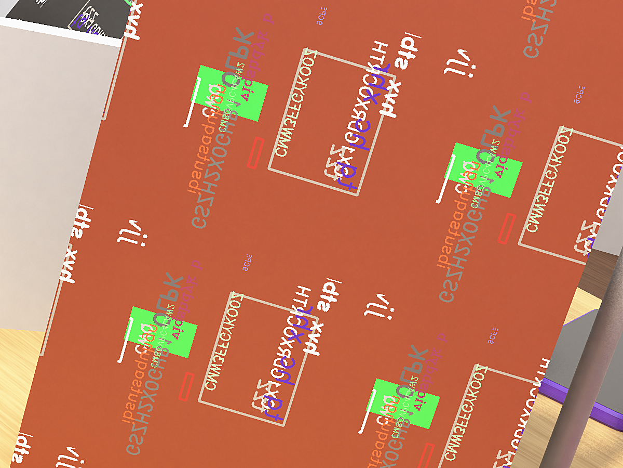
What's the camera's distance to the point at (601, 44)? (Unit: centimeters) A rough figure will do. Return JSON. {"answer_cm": 45}
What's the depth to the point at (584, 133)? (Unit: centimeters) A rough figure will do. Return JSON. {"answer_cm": 45}
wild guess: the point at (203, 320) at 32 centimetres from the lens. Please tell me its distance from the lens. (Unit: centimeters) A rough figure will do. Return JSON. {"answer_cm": 48}
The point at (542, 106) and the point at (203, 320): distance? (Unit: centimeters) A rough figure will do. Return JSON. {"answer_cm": 12}
